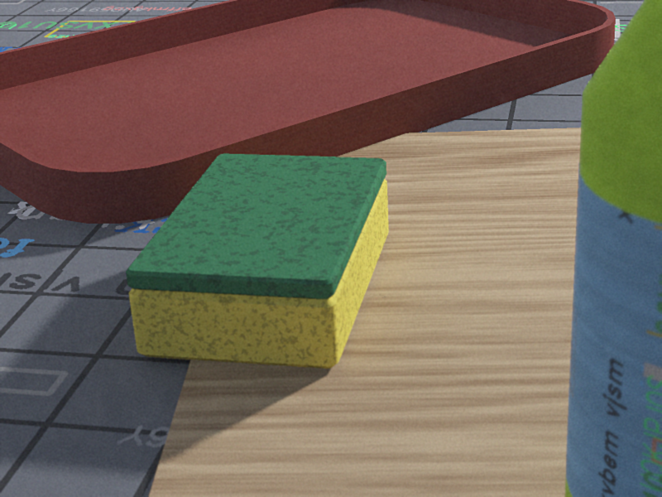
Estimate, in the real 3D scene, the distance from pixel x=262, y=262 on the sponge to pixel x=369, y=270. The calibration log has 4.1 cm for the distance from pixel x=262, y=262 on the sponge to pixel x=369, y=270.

4.1 cm

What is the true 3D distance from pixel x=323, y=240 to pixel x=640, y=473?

About 10.6 cm

